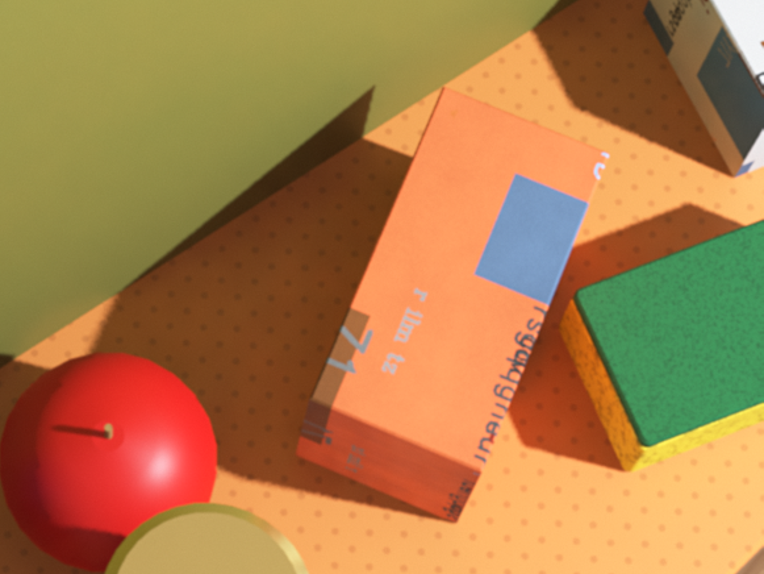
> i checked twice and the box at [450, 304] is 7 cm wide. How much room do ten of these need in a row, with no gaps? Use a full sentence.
Going by the figure you gave, it's 70 cm.
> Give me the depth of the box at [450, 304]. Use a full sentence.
The camera depth at the box at [450, 304] is 111 cm.
